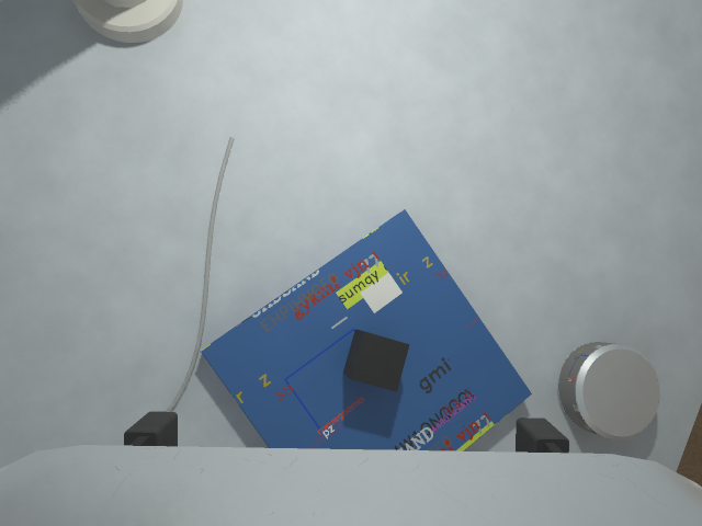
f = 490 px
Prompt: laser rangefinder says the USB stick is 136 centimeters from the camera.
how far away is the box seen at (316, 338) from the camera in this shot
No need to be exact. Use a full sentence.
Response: The range from the camera to the box seen at (316, 338) is 41 centimeters.

